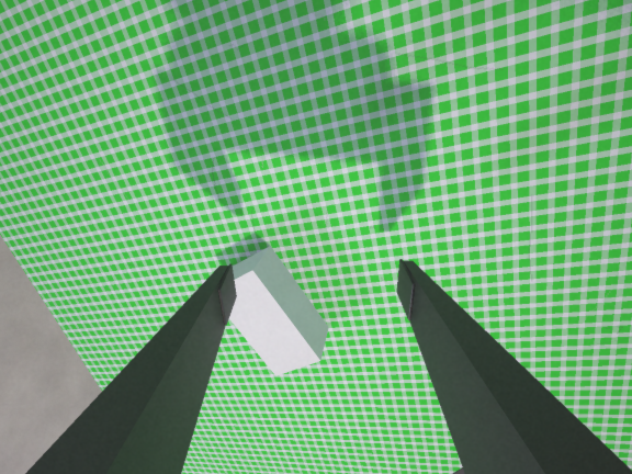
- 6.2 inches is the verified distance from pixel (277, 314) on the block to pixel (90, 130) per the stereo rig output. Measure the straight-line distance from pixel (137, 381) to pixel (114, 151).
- 6.6 inches.
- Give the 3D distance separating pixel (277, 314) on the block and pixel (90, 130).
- 6.2 inches.
